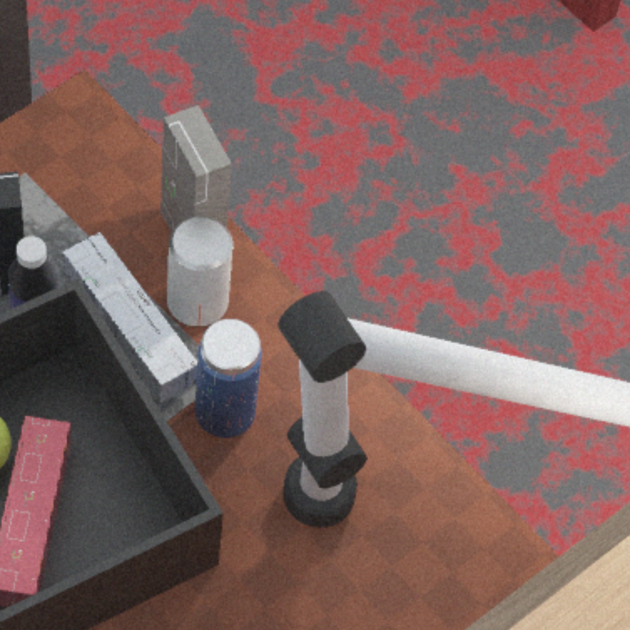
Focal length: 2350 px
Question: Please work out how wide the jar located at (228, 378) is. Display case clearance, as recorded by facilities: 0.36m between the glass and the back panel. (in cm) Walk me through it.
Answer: Depth ≈ 234.1 cm
Endpoints: (197, 375), (257, 381)
Apparent span = √((257 − 197)² + (381 − 375)²) = 60 px
True span = depth × apparent span / focal length = 234.1 × 60 / 2350 = 6.0 cm
